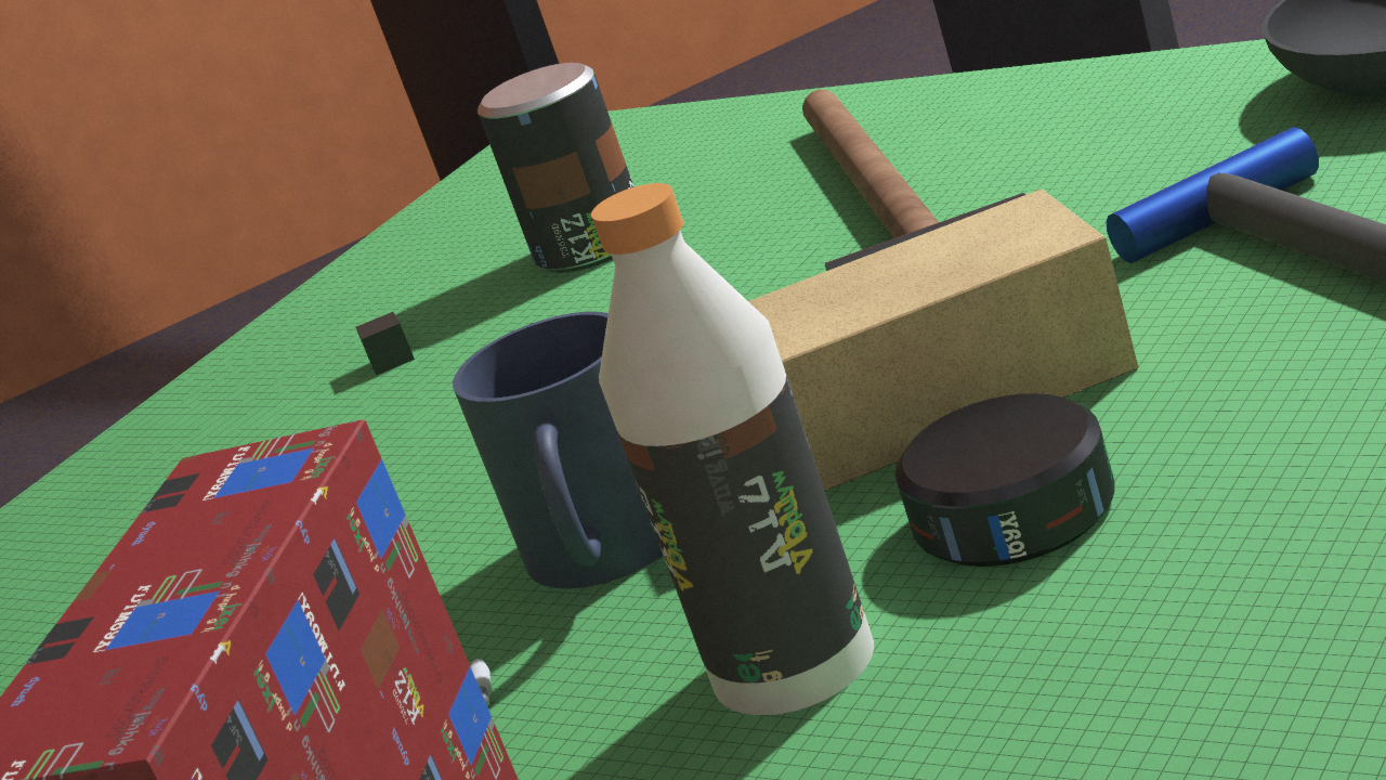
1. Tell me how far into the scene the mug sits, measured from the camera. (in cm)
87.9
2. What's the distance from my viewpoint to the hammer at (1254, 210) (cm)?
101.4
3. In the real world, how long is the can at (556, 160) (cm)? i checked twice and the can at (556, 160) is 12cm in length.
12
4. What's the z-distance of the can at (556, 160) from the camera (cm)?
121.3
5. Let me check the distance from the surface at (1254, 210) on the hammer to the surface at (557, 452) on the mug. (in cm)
35.7
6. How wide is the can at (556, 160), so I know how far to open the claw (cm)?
7
